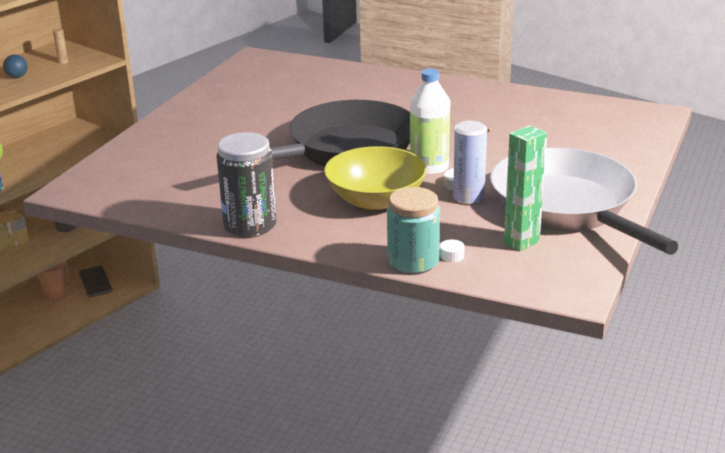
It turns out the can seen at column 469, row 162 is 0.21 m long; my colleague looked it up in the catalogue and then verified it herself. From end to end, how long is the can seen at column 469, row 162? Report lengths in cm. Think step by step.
Actual size ≈ 21.0 cm (given)
No estimate is needed, so the answer is 21.0 cm.
